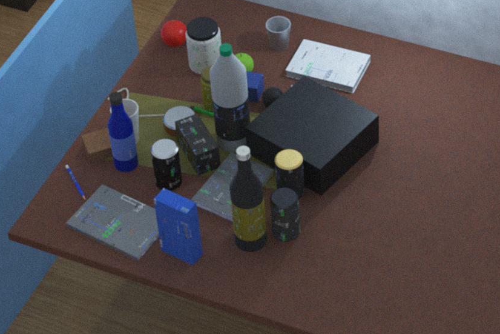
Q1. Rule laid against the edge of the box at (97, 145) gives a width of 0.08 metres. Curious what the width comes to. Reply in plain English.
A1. The box at (97, 145) measures 0.08 metres across.

